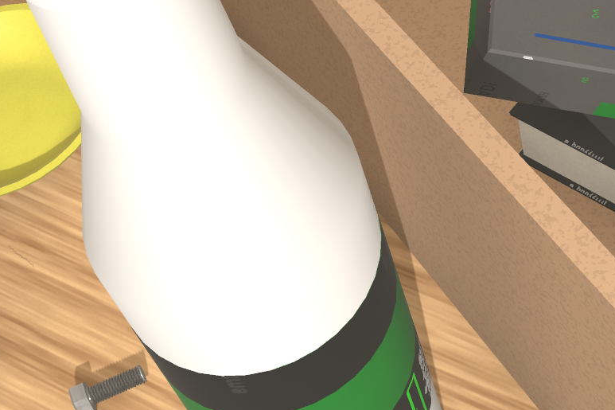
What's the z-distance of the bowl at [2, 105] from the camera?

Approx. 502 millimeters.

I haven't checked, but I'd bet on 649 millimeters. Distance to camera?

Approx. 502 millimeters.

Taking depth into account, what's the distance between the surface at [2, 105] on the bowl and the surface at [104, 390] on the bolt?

Approx. 129 millimeters.

